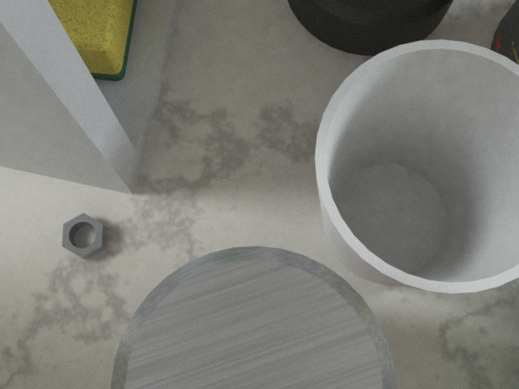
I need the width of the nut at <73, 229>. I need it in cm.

2 centimeters

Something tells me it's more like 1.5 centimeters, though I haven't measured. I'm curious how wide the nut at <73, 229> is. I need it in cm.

2 centimeters

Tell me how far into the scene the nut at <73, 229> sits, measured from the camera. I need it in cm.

27.8 centimeters

